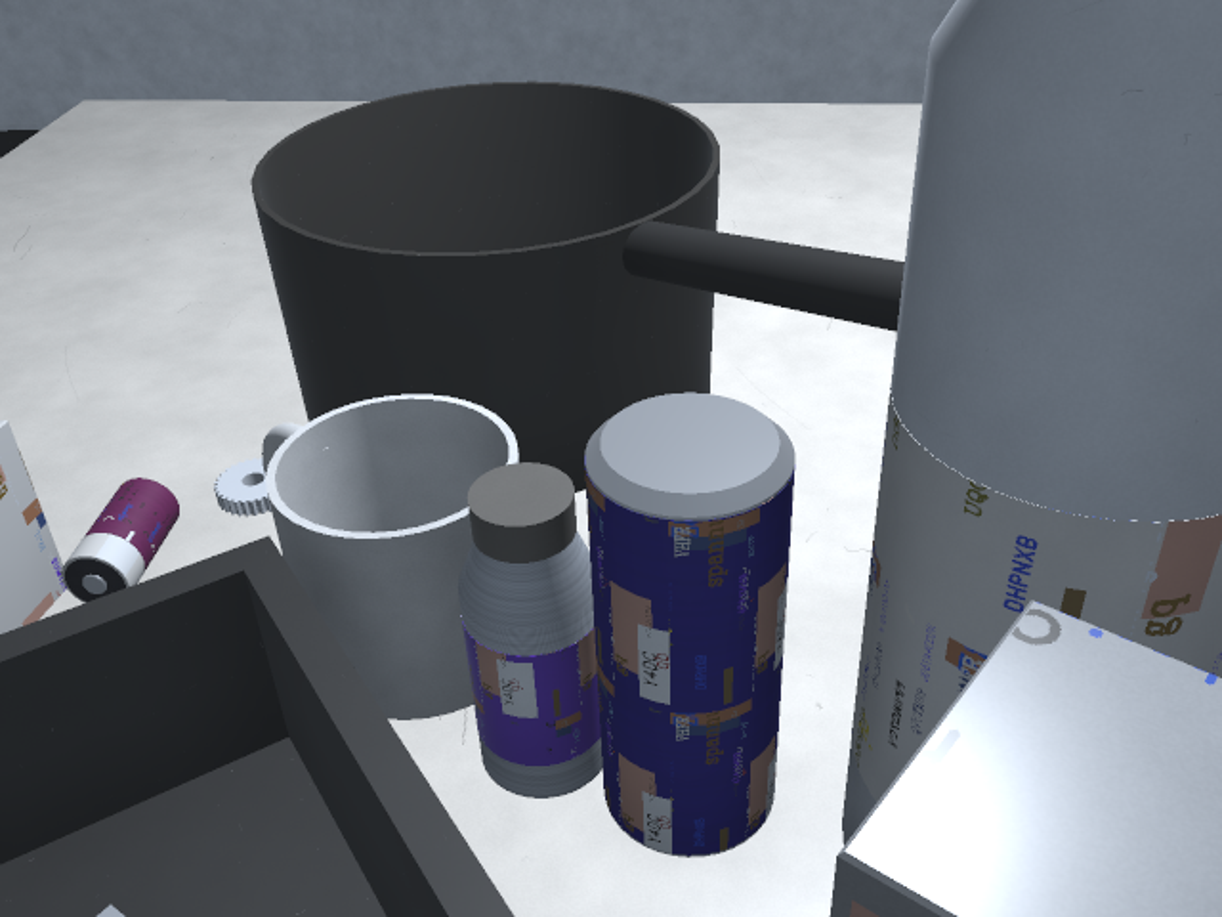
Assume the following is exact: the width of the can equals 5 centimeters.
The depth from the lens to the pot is 45.5 centimeters.
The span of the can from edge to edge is 5 centimeters.
